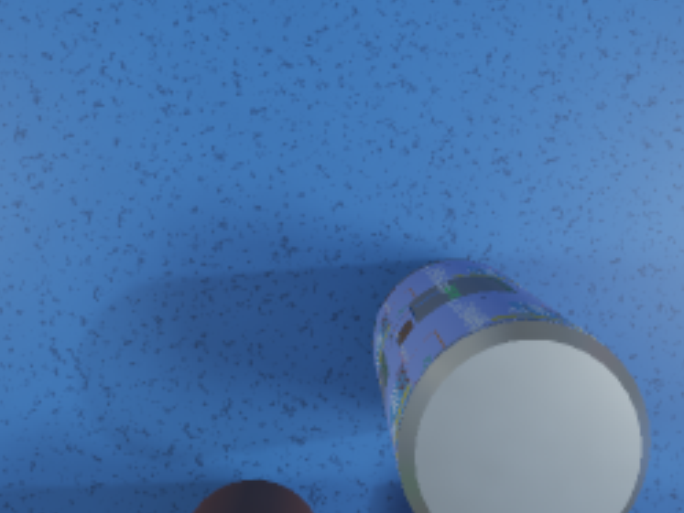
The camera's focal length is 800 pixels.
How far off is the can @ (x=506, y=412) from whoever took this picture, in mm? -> 202 mm
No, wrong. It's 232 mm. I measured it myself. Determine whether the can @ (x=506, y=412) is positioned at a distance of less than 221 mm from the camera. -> nope
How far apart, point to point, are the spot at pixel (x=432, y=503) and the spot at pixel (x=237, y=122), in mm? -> 193 mm
